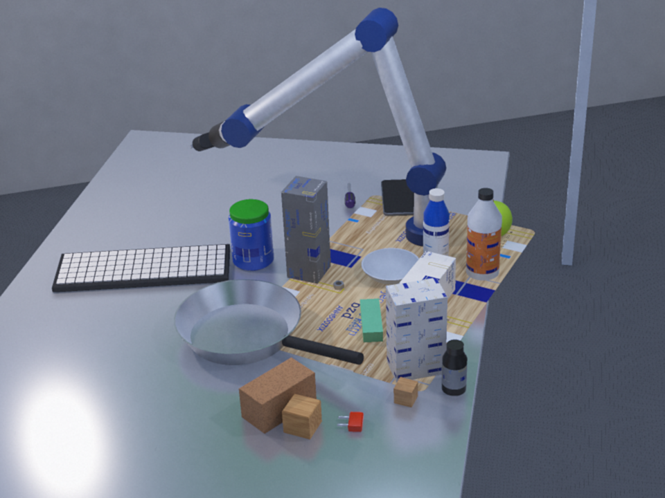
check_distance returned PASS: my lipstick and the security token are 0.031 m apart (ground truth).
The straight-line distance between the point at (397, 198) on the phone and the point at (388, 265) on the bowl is 0.27 m.
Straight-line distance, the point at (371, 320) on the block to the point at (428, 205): 0.29 m.
